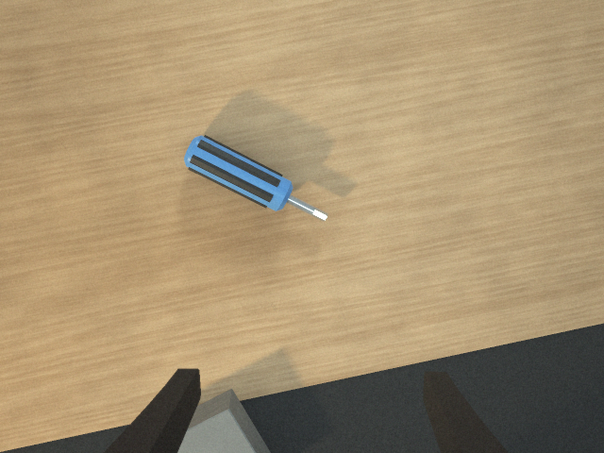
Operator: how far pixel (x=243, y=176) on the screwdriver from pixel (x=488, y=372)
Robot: Approx. 248 millimeters
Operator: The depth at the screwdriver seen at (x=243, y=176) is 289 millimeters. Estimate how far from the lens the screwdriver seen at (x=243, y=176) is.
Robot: 289 millimeters
